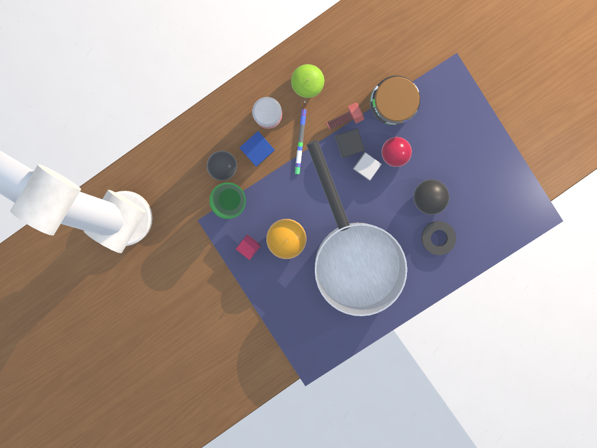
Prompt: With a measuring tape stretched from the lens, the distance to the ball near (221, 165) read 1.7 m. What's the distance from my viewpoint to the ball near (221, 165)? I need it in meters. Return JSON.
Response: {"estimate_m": 1.7}

